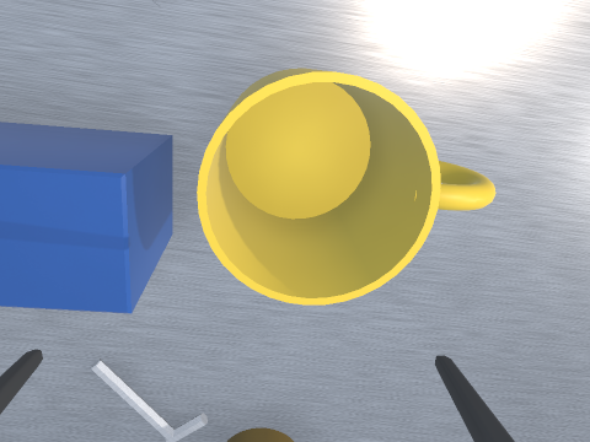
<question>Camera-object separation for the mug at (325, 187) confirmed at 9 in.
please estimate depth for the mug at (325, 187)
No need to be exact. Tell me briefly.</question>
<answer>I'll go with the given 9 in.</answer>
